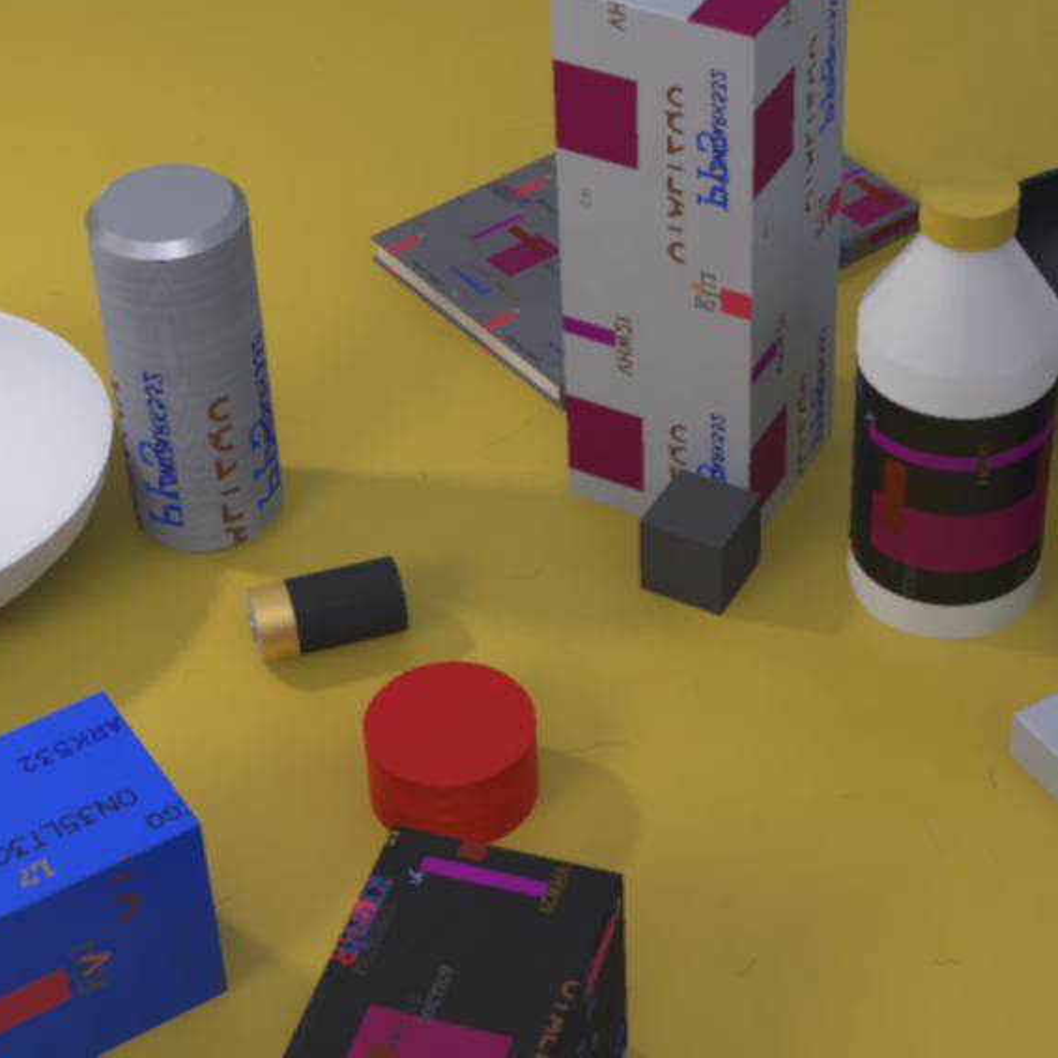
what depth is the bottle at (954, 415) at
88 cm

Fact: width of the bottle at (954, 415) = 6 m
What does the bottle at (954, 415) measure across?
About 6 cm, going by the photo. Is 6 m a typo?

